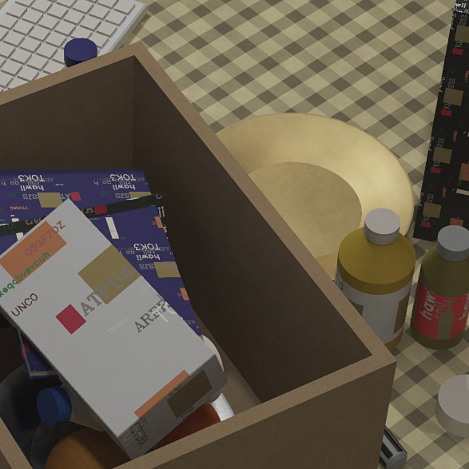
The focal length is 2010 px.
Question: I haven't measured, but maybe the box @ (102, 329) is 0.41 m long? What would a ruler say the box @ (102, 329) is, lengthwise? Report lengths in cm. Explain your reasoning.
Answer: Distance: about 156.0 cm
Edge pixels: (22, 237), (184, 419)
Size in pixels = sqrt((184 - 22)^2 + (419 - 237)^2) = 244 px
Real size = distance * size in pixels / focal length = 156.0 * 244 / 2010 = 18.9 cm
